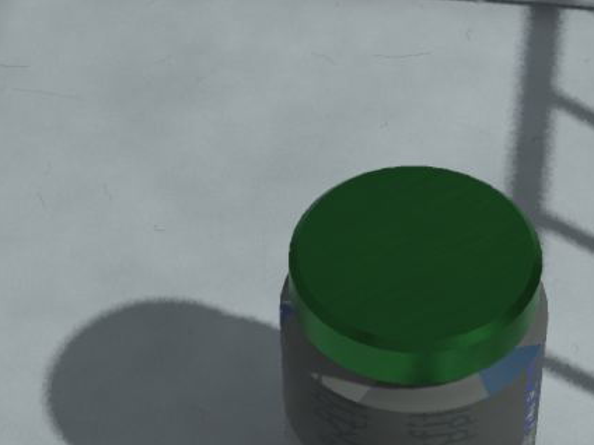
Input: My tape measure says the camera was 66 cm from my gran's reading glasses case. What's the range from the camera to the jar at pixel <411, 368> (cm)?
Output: The z-distance from the camera to the jar at pixel <411, 368> is 47.6 centimeters.
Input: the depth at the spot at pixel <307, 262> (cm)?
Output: In camera coordinates, the spot at pixel <307, 262> has a depth of 48.9 centimeters.
